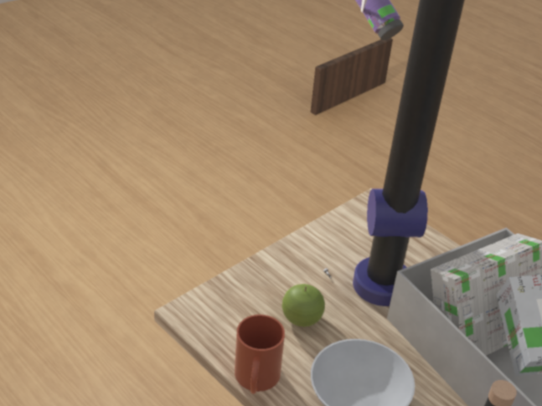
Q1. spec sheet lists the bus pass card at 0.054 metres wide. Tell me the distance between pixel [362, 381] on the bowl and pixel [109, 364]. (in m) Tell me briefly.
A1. Close to 1.29 metres.

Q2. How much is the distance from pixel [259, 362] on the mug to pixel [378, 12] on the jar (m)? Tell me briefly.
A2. Estimated: 0.8 metres.

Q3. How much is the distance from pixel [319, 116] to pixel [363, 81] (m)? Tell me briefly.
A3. 0.31 metres

